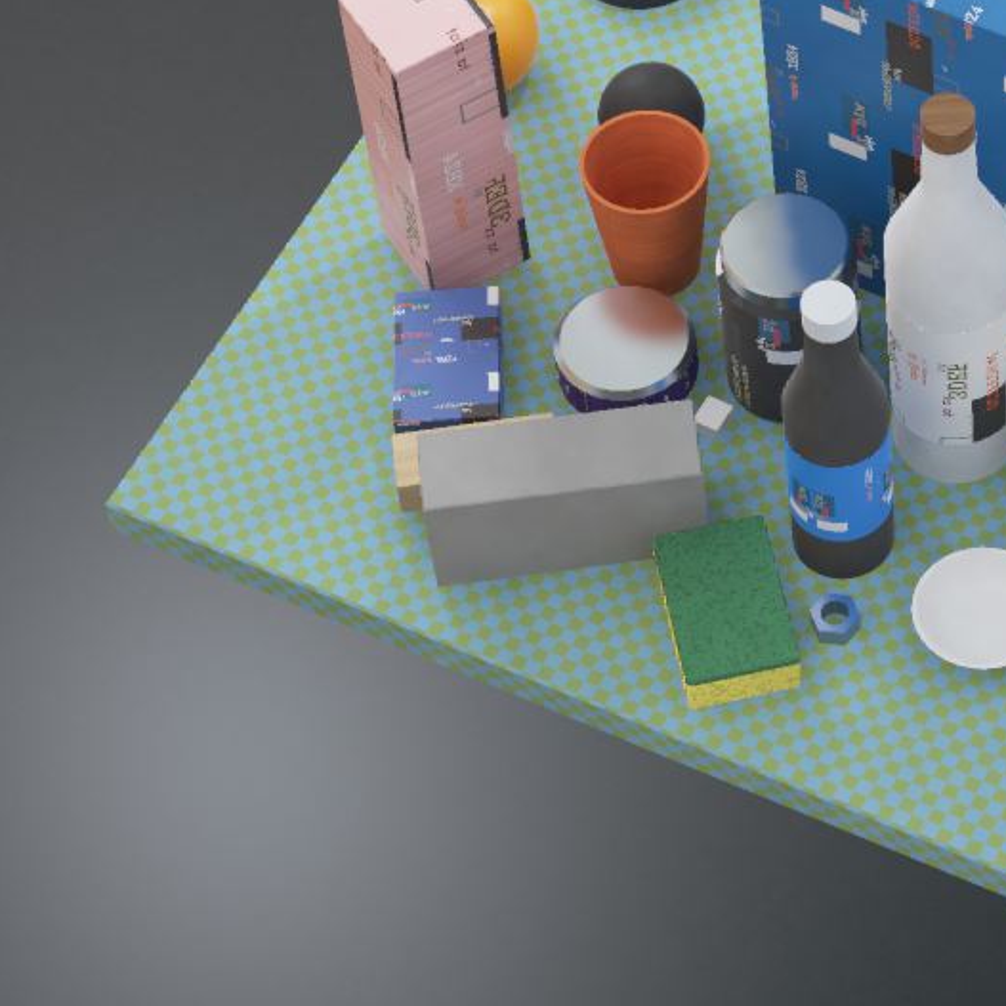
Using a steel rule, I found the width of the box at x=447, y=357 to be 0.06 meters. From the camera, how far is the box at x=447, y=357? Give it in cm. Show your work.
Actual size = 6.0 cm (your figure)
Endpoints: (394, 359), (503, 359)
Apparent size = 503 - 394 = 109 px
Focal length ~ 4460 px
Distance = focal length * actual size / apparent size = 4460 * 6.0 / 109 = 245.5 cm
